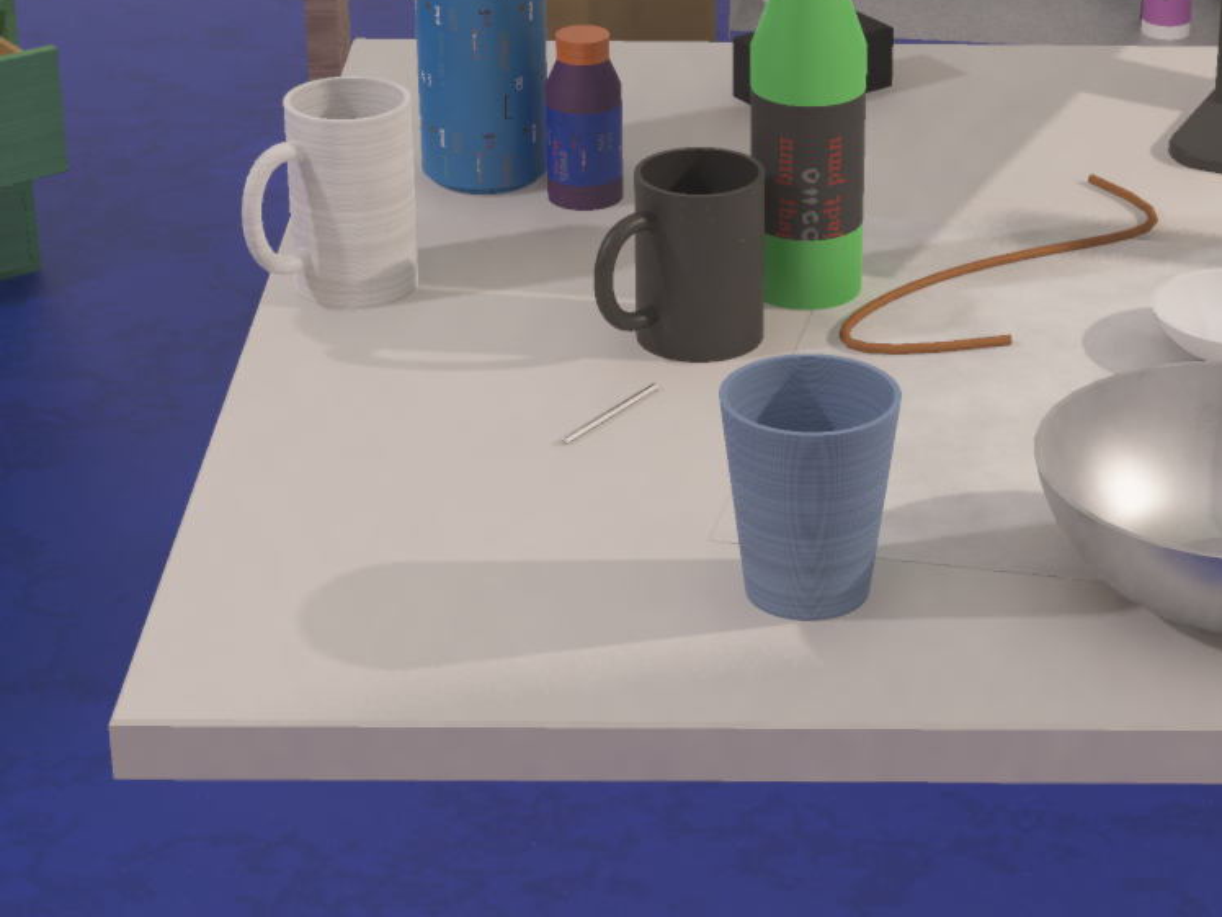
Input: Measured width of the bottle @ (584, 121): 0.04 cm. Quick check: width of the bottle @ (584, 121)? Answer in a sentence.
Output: I think there's been a mix-up: it looks like 0.04 metres, not 0.04 cm.
